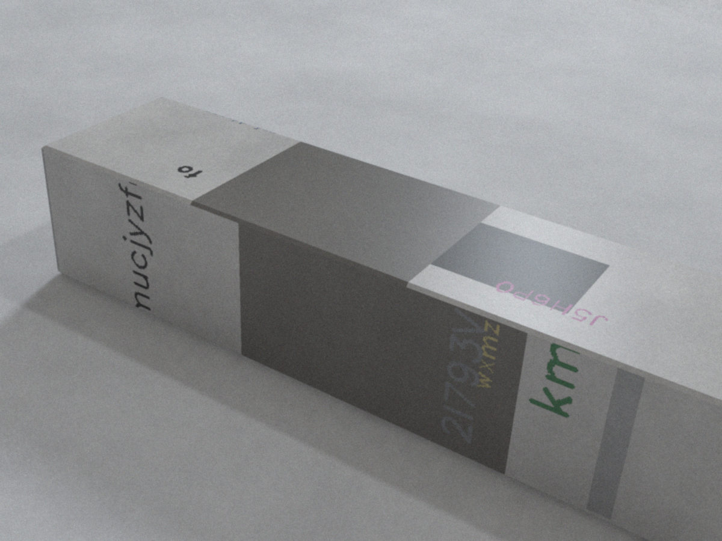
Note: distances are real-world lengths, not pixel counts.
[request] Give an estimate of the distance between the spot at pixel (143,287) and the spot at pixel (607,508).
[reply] 124 millimeters
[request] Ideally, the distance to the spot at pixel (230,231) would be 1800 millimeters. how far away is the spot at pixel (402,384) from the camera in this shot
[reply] 213 millimeters
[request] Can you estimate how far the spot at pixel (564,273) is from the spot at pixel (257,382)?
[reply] 76 millimeters
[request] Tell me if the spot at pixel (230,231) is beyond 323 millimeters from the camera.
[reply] No
